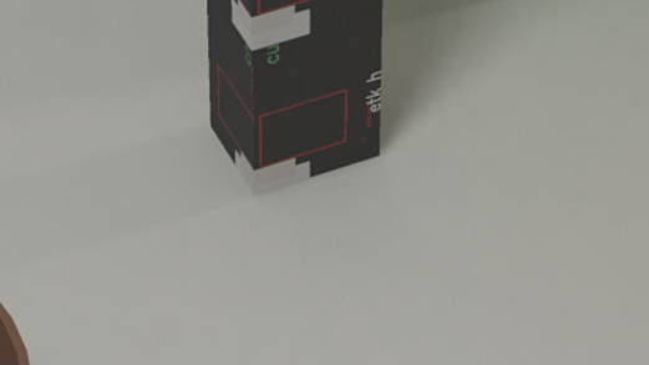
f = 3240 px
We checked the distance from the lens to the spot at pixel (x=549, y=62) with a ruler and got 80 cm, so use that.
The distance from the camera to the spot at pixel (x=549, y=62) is 80 cm.
